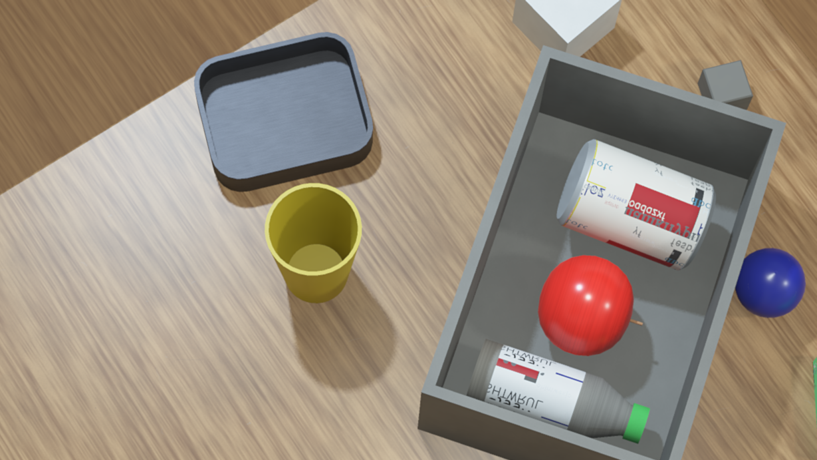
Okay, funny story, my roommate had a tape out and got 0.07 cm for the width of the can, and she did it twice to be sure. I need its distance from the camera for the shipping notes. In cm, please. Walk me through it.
0.07 cm can't be right, so I'll go by the picture.
Physical span ≈ 7.2 cm
Edges: (620, 247), (653, 162)
Span in pixels = √((653 − 620)² + (247 − 162)²) = 91 px
Focal length ≈ 2200 px
Depth = focal length × physical span ÷ span in pixels = 2200 × 7.2 ÷ 91 = 174.1 cm
